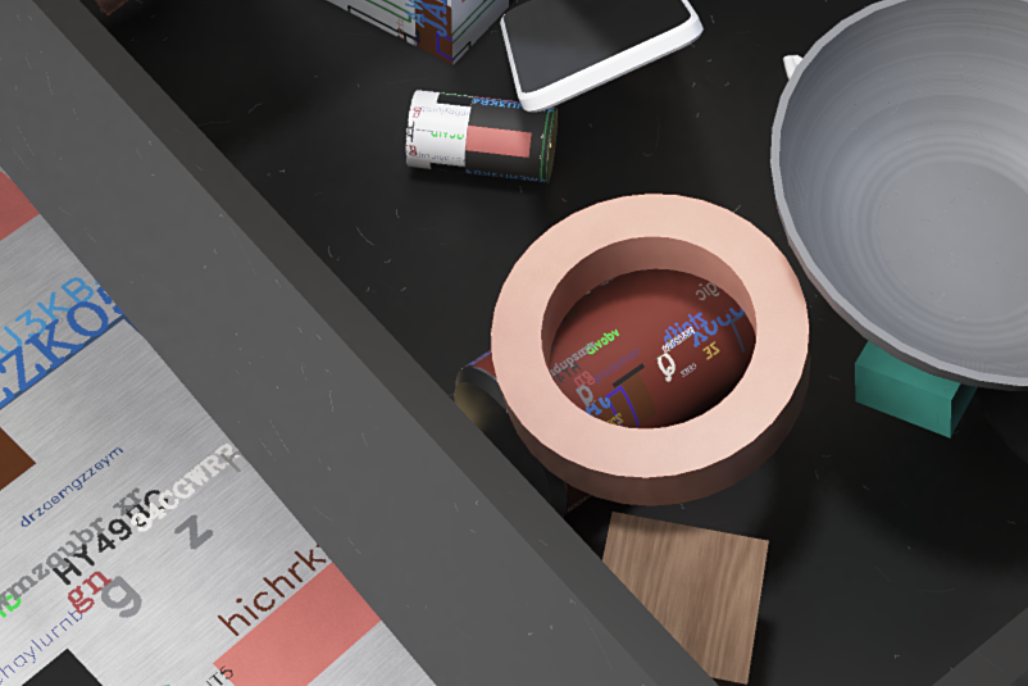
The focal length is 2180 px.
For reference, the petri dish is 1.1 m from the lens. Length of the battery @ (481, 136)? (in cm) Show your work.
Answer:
Depth ~ 91.8 cm
Edges: (408, 127), (553, 144)
Apparent size = sqrt((553 - 408)**2 + (144 - 127)**2) = 146 px
Physical size = depth * apparent size / focal length = 91.8 * 146 / 2180 = 6.1 cm
